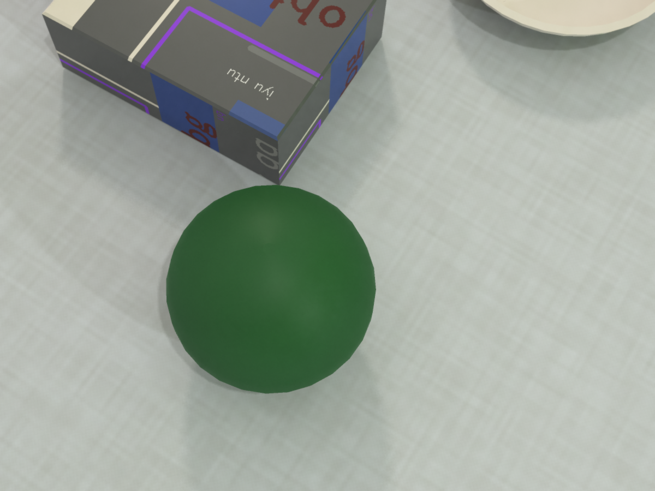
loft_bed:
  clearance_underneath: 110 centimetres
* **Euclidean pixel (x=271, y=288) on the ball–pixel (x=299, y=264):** 0.9 centimetres
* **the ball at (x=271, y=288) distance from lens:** 24.1 centimetres
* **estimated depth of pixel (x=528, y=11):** 33.6 centimetres
